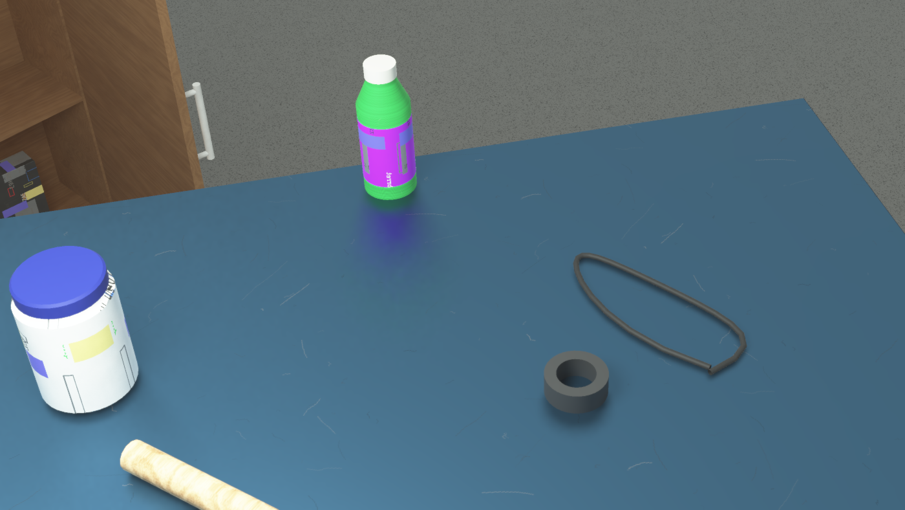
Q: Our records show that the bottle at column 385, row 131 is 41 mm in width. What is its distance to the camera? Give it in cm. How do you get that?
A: Physical size = 4.1 cm (as stated)
Opposite edges: (358, 130), (412, 124)
Size in the image = √((412 − 358)² + (130 − 124)²) = 54 px
Focal length ≈ 1310 px
Distance = focal length × physical size ÷ size in the image = 1310 × 4.1 ÷ 54 = 99.5 cm
